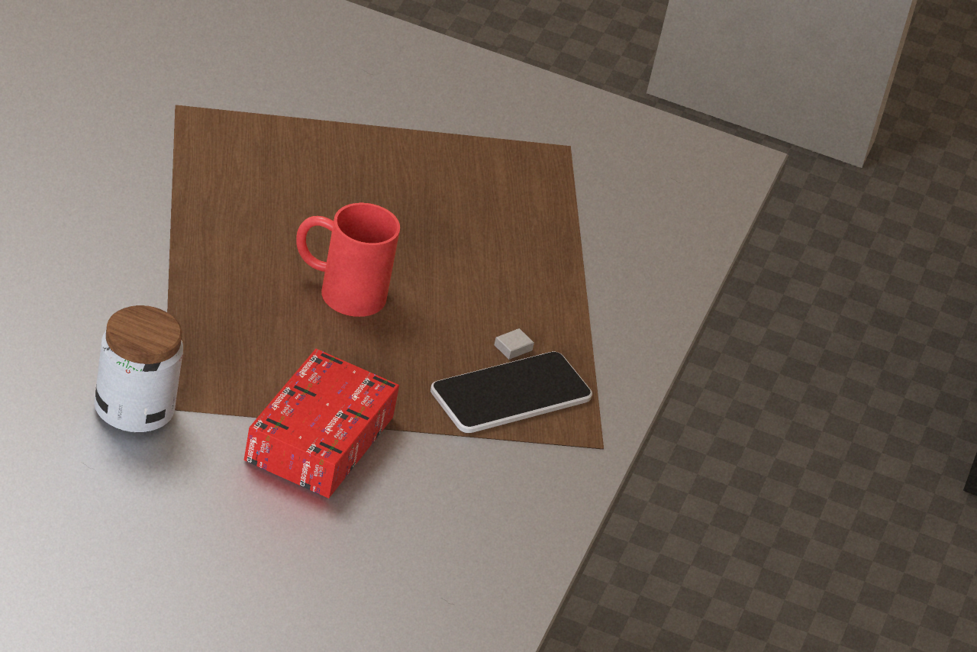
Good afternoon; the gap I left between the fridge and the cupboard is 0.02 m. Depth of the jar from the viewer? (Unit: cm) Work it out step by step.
Real size ≈ 12.1 cm
Edge pixels: (131, 432), (147, 306)
Size in pixels = √((147 − 131)² + (432 − 306)²) = 127 px
Focal length ≈ 3340 px
Depth = focal length × real size / size in pixels = 3340 × 12.1 / 127 = 318.2 cm
